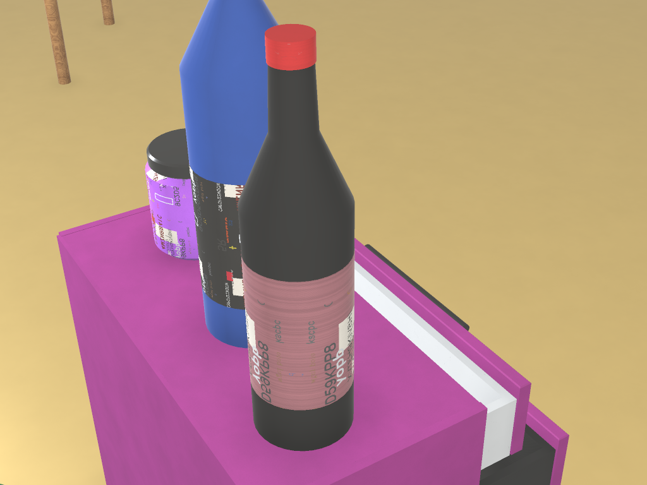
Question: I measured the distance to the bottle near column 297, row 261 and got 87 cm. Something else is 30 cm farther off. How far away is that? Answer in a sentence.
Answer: That would be 117 cm.

